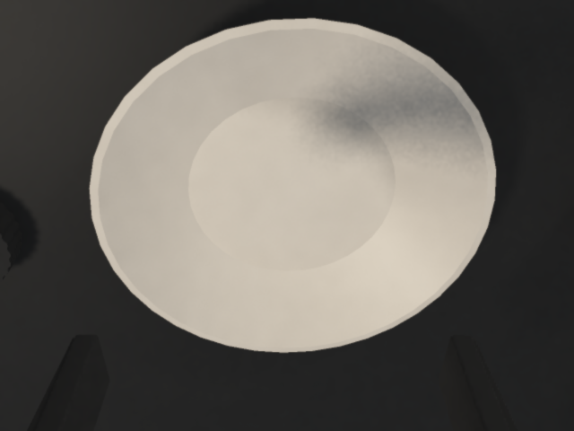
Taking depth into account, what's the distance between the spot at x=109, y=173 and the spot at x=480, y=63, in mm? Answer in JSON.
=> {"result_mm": 141}
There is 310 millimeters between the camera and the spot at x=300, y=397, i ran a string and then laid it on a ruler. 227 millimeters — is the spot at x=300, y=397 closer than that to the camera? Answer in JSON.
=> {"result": false}
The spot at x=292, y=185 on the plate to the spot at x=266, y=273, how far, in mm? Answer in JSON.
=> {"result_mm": 50}
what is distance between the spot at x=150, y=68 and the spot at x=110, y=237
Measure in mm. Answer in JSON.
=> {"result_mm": 67}
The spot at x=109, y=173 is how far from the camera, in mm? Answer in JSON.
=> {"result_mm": 188}
